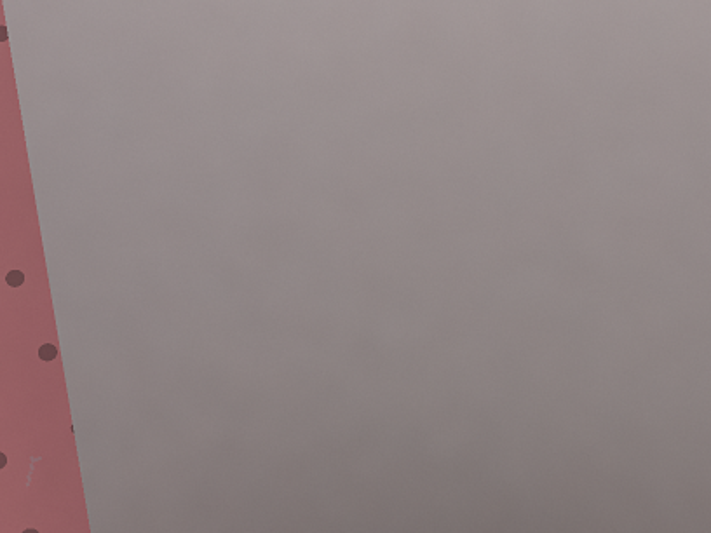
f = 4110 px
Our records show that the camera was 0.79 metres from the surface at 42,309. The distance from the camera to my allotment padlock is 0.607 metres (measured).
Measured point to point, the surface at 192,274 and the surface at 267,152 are 0.034 metres apart.
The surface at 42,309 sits 0.79 metres from the camera.
